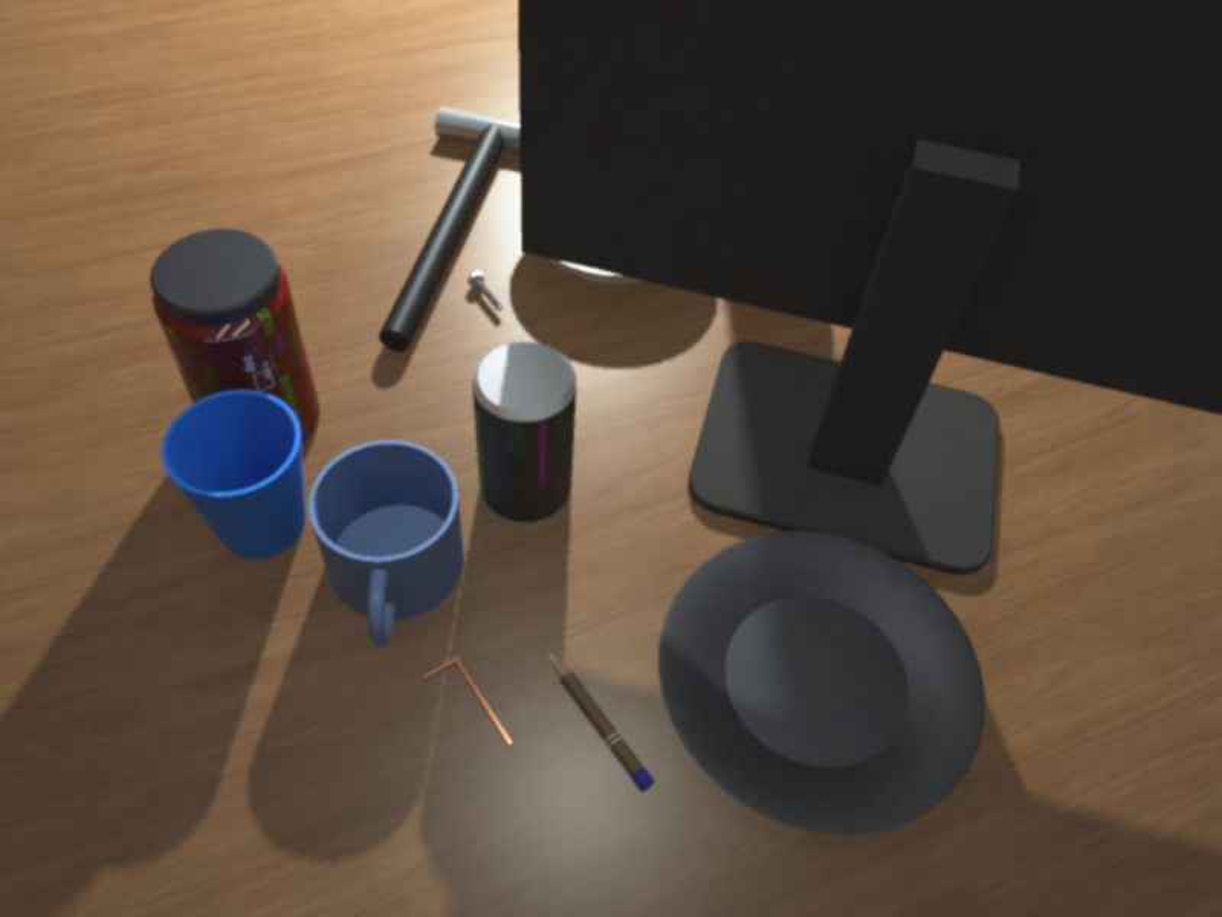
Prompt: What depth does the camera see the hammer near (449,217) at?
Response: 889 millimeters

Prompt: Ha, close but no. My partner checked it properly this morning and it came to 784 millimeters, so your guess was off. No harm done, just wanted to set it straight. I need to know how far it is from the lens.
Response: 784 millimeters

